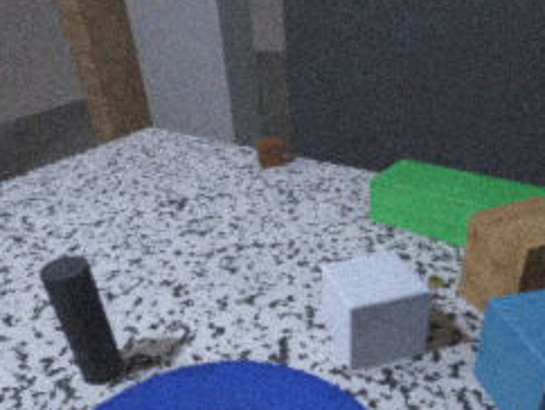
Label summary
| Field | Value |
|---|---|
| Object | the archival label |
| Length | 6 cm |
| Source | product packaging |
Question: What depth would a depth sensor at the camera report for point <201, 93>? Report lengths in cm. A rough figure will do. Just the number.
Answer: 197

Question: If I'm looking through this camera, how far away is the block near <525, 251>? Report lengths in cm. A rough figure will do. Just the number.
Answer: 28

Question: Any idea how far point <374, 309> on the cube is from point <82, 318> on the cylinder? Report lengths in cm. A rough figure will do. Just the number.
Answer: 17

